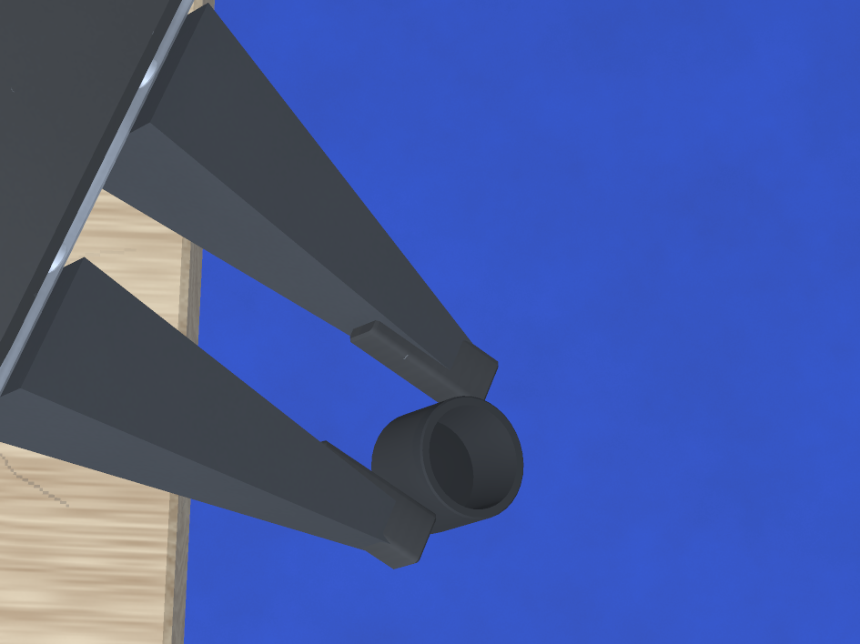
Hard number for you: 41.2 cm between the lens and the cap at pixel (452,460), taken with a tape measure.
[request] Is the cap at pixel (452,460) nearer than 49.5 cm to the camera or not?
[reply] yes
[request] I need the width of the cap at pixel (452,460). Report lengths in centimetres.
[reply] roughly 1.7 cm
